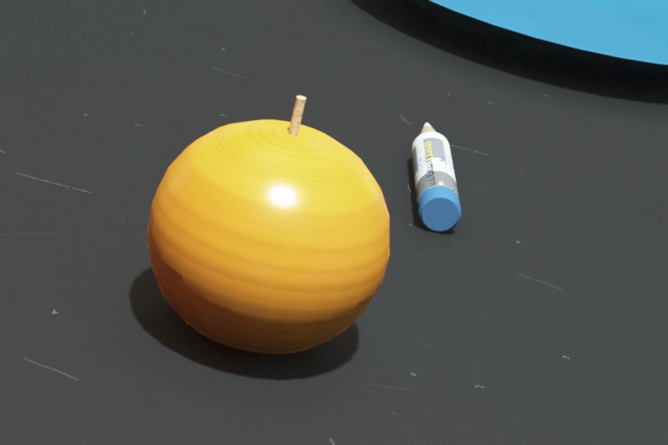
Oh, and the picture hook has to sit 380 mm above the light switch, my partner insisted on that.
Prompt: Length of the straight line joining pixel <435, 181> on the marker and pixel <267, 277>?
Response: 148 mm

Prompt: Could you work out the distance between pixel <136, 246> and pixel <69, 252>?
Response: 22 mm

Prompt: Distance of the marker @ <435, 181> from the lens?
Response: 500 mm

